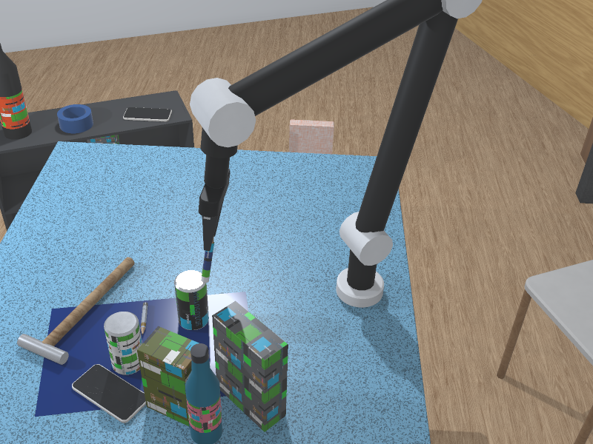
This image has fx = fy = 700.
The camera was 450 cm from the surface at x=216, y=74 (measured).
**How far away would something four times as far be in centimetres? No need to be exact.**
1800 cm

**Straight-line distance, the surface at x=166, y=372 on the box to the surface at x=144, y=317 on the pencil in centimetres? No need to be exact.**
32 cm

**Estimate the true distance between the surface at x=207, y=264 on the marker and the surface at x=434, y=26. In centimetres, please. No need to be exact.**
64 cm

